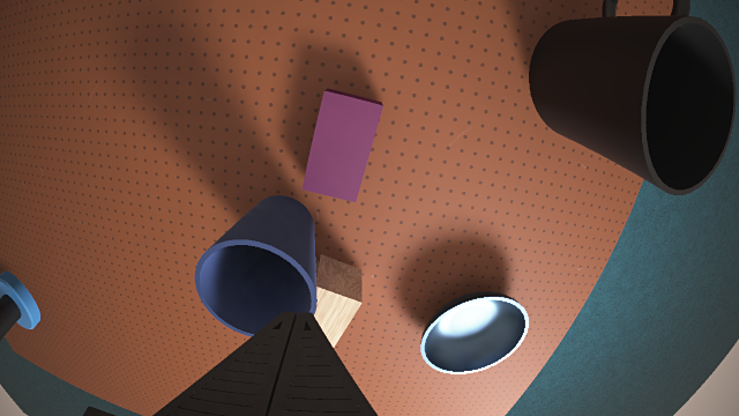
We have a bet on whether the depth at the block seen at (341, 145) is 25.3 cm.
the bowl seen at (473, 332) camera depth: 28.4 cm.
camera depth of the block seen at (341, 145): 19.5 cm.
